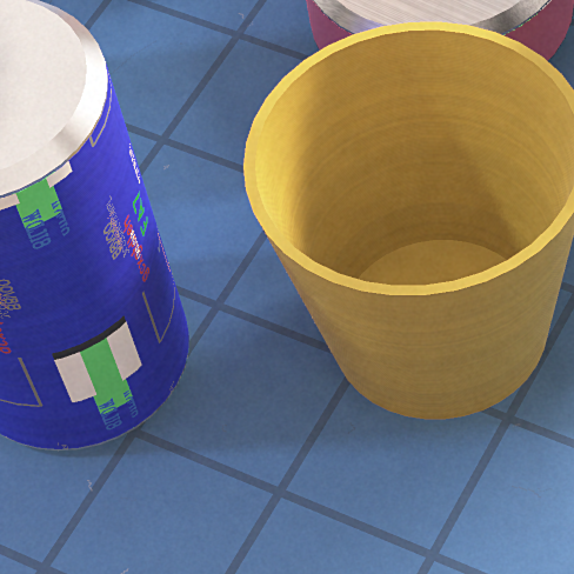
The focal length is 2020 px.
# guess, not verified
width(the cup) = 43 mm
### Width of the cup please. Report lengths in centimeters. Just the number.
8.6

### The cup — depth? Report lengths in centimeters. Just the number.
59

